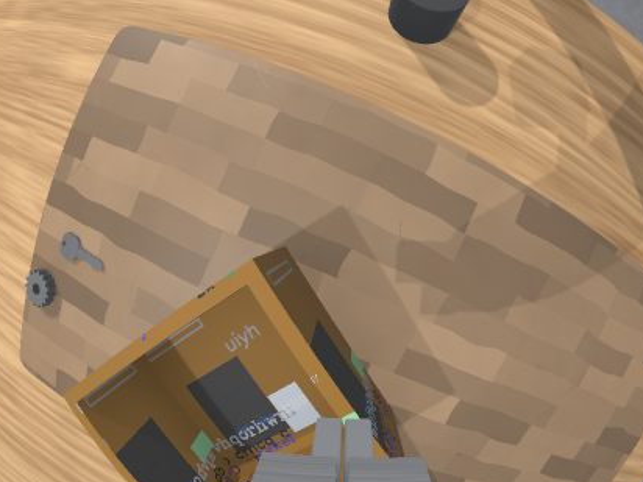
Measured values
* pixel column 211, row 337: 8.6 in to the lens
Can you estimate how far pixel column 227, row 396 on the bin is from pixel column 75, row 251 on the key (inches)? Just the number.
5.8
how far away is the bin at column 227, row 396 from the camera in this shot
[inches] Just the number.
8.7
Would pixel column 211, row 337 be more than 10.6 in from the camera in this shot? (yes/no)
no
